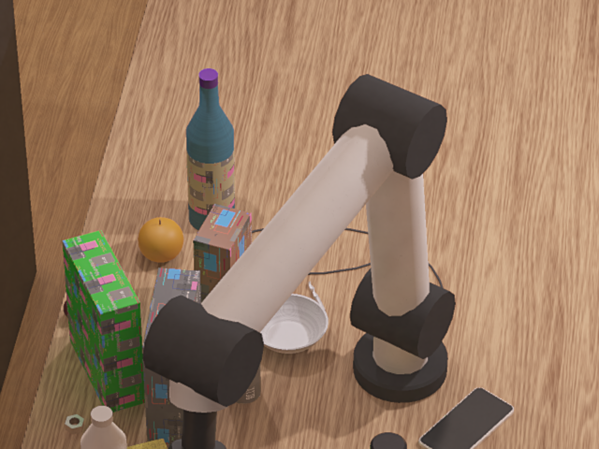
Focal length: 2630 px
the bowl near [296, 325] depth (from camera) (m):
4.09
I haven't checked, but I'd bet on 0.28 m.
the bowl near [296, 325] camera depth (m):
4.09
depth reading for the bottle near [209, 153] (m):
4.13
